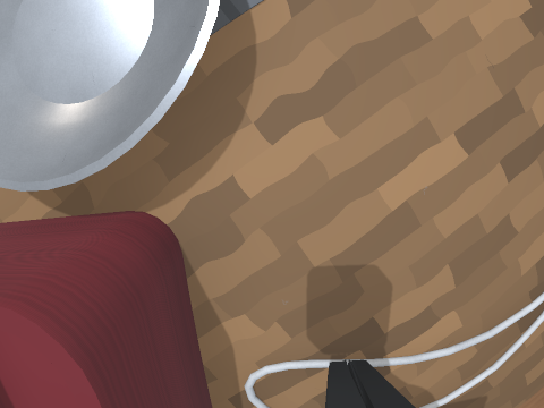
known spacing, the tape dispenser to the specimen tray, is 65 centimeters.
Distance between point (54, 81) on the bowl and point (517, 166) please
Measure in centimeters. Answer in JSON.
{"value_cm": 20}
